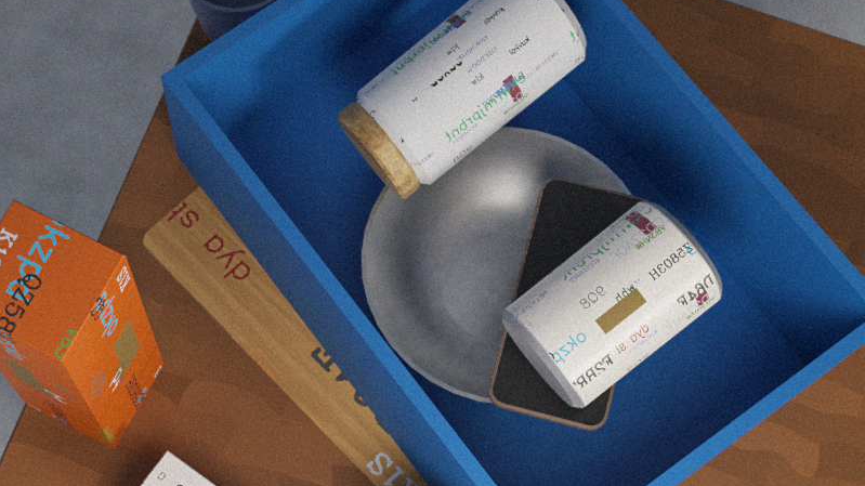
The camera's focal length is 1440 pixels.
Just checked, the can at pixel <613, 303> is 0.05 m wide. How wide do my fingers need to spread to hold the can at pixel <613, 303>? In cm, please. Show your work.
Actual size ≈ 5.0 cm (your figure)
So the width is 5.0 cm.
